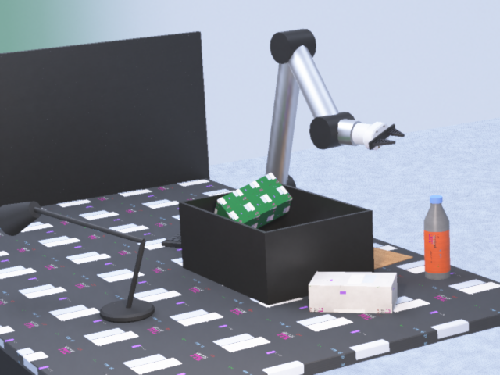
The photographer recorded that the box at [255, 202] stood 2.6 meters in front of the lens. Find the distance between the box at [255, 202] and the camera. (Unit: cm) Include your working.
Distance ≈ 260.0 cm (as stated)
Answer: 260.0 cm
